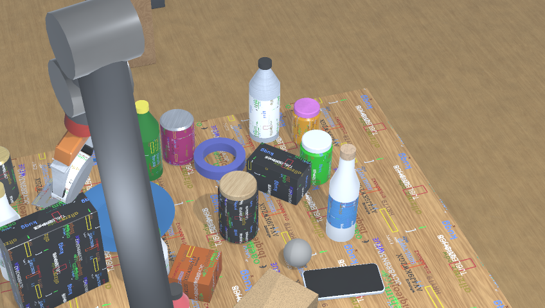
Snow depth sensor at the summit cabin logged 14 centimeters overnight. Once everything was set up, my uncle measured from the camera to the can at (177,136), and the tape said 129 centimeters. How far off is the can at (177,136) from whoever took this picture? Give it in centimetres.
129 centimeters
